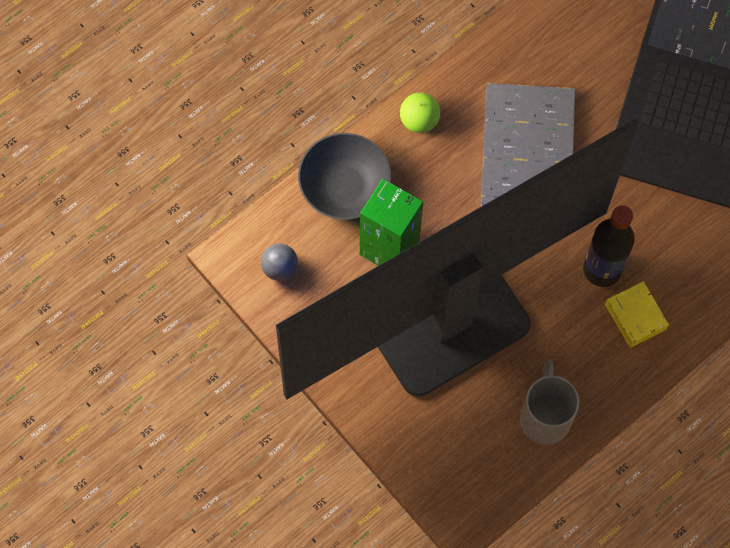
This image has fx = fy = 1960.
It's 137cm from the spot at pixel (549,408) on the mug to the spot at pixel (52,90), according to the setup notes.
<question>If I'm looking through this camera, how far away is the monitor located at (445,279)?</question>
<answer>~245cm.</answer>
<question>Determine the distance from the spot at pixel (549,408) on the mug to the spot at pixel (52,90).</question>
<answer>137cm.</answer>
